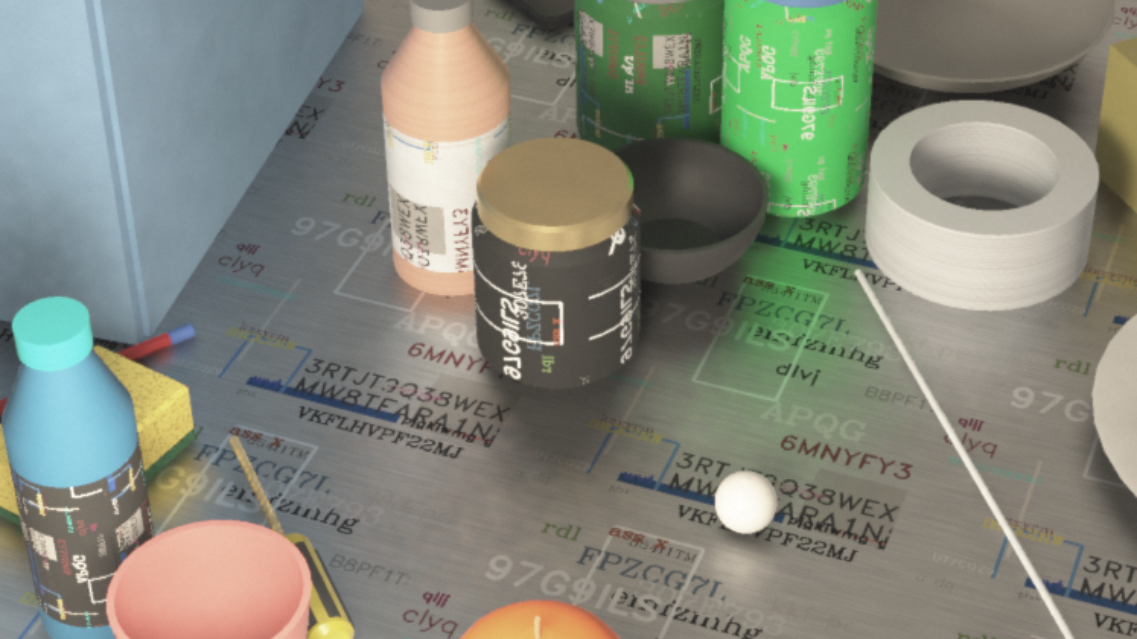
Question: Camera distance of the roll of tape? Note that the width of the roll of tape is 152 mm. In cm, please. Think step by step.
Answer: Real span ≈ 15.2 cm, as given
Edge pixels: (867, 190), (1092, 220)
Span in pixels = √((1092 - 867)² + (220 - 190)²) = 227 px
Focal length ≈ 2480 px
Depth = focal length × real span / span in pixels = 2480 × 15.2 / 227 = 166.1 cm
